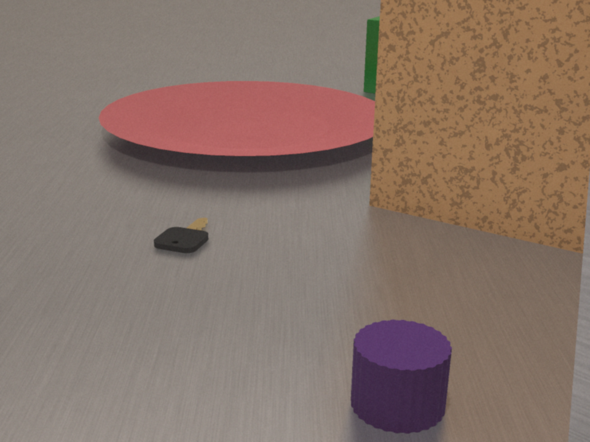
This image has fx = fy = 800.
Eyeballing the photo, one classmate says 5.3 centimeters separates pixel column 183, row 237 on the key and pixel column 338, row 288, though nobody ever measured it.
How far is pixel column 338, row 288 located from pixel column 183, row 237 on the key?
About 10.9 centimeters.

